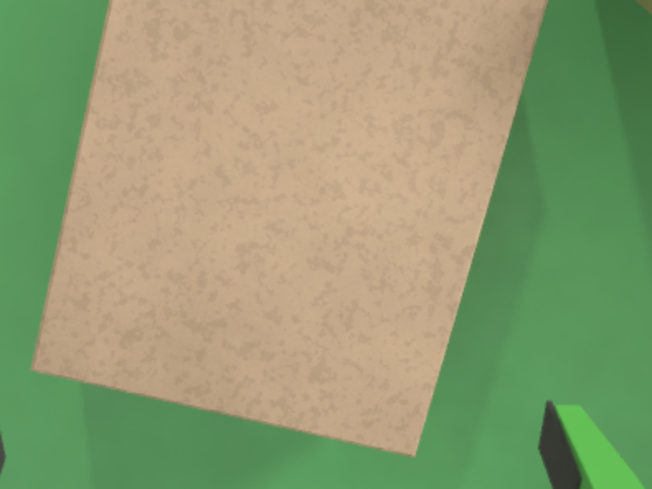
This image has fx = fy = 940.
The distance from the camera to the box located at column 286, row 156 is 7.8 inches.
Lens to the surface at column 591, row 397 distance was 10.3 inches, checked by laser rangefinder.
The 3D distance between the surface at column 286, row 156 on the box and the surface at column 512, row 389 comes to 4.1 inches.
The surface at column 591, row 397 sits 10.3 inches from the camera.
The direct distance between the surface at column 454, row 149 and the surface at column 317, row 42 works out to 1.4 inches.
